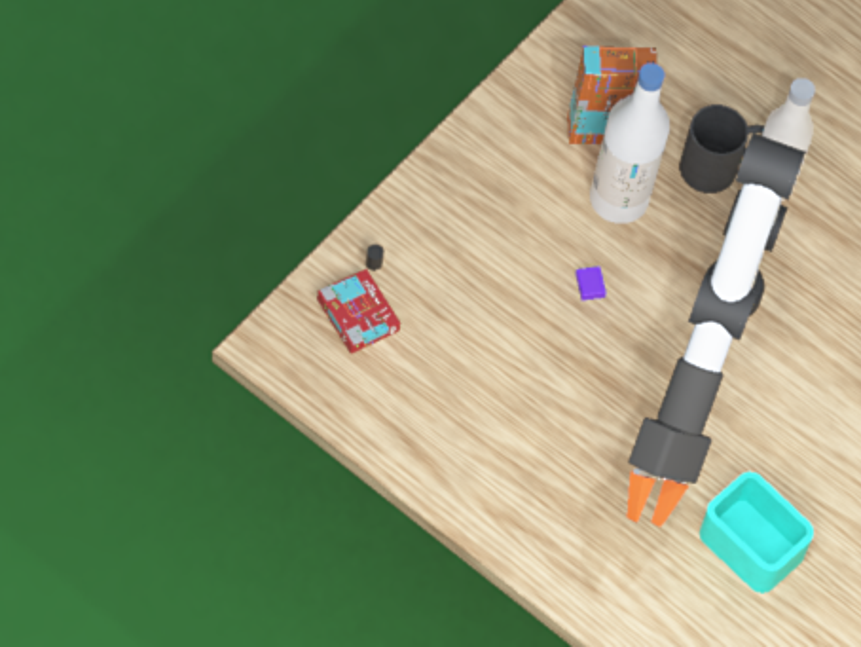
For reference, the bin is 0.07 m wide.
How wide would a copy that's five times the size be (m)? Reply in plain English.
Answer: Going by the figure you gave, it's 0.35 m.
